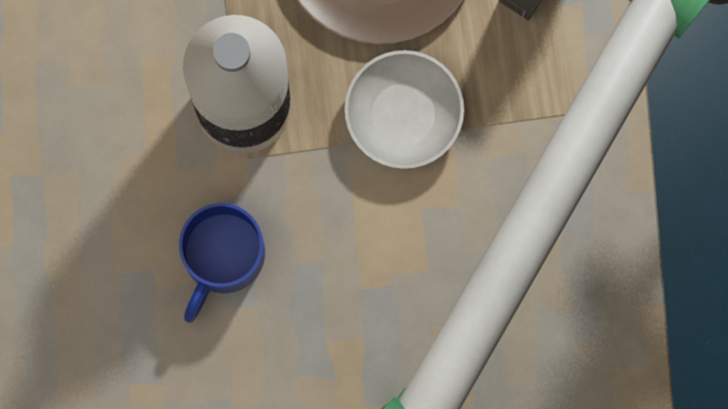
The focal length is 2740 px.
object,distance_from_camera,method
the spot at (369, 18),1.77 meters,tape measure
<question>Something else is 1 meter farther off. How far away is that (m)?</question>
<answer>2.77 meters.</answer>
